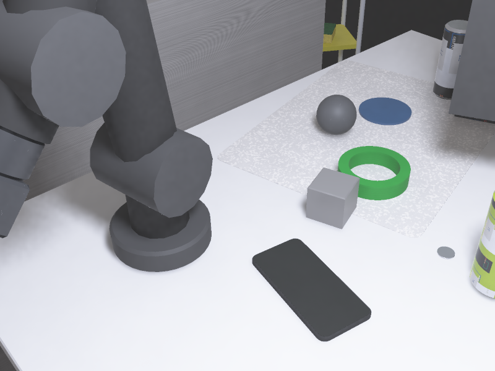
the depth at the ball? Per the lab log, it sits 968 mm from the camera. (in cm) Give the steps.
Distance = 96.8 cm, as given
So the depth is 96.8 cm.
